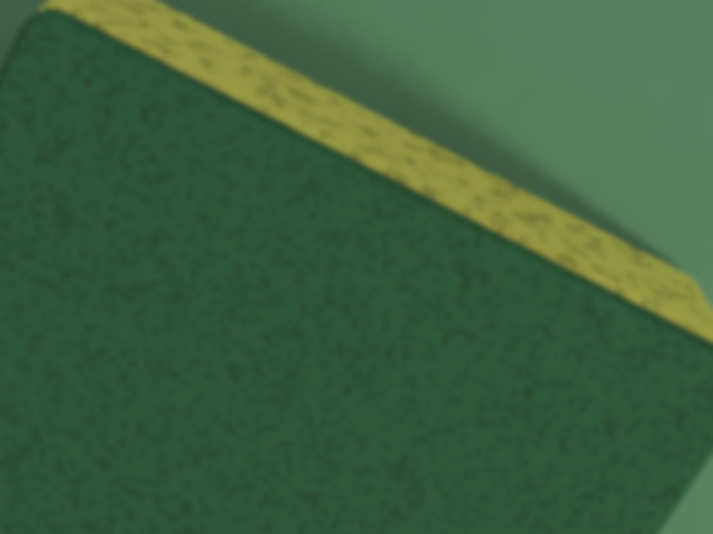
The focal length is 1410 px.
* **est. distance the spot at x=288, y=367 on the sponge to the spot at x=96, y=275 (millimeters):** 27
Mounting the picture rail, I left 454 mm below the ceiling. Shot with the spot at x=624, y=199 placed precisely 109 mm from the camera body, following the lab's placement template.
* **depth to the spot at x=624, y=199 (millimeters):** 109
